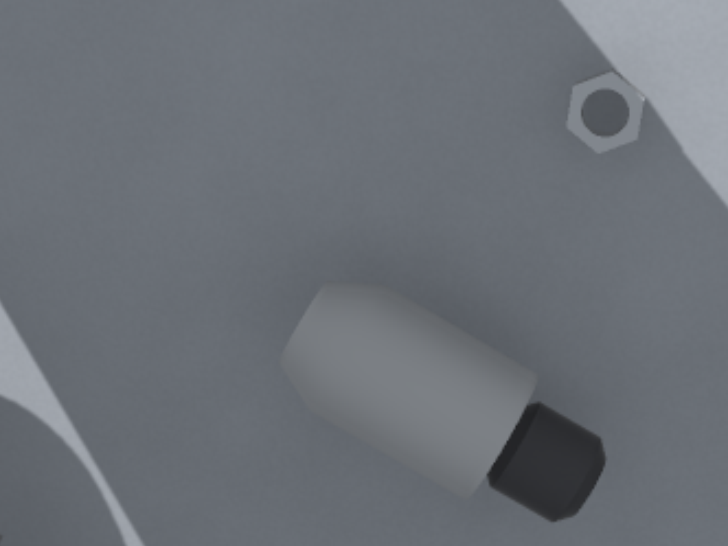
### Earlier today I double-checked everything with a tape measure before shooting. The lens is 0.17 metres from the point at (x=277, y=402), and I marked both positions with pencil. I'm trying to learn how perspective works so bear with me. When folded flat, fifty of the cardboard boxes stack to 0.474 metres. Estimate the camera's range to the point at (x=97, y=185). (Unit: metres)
0.168

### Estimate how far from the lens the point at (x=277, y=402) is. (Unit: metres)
0.17

